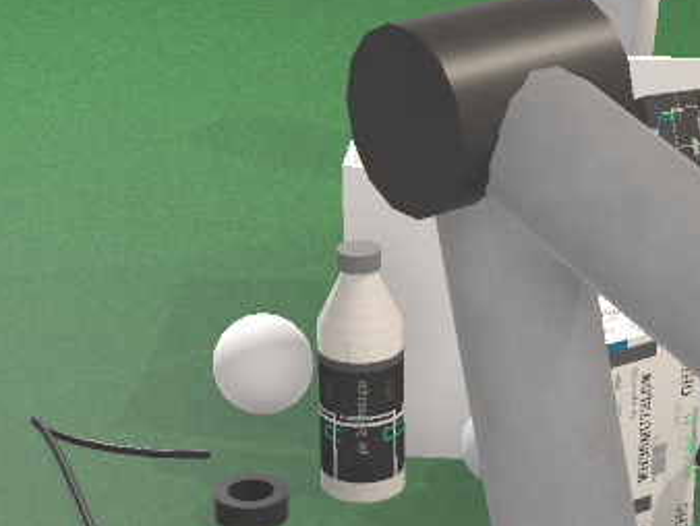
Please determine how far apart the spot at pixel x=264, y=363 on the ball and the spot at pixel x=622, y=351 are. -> Around 32 cm
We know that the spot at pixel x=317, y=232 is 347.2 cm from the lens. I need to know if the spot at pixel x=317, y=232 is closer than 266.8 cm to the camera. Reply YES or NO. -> NO
